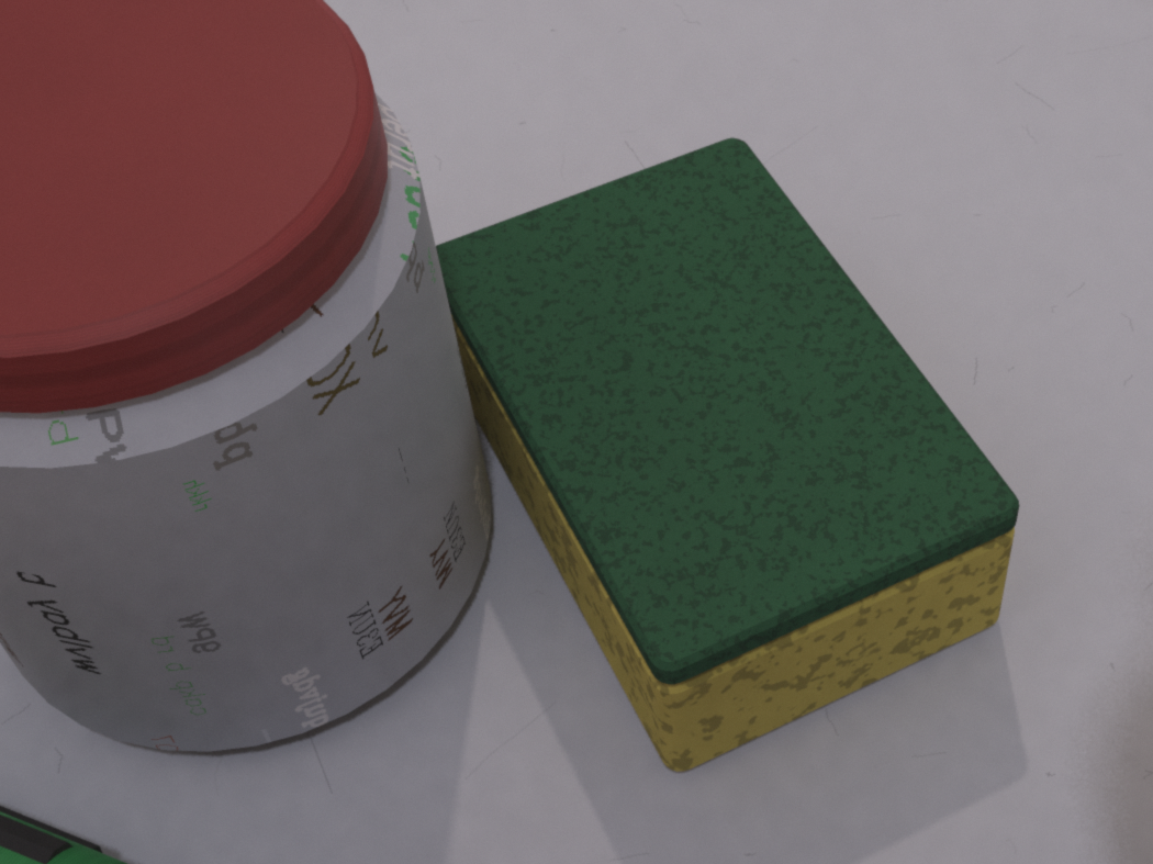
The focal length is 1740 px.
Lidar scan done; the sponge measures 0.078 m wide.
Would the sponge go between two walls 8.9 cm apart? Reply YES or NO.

YES.

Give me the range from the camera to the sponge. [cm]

31.6 cm.

